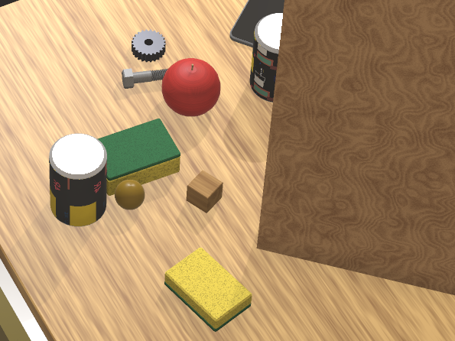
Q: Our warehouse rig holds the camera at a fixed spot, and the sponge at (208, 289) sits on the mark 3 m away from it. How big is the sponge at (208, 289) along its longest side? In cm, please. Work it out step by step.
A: Distance from the camera = 300.0 cm (from the question)
Endpoints: (180, 262), (236, 316)
Size in the image = √((236 − 180)² + (316 − 262)²) = 78 px
Focal length ≈ 1950 px
True size = distance from the camera × size in the image ÷ focal length = 300.0 × 78 ÷ 1950 = 12.0 cm
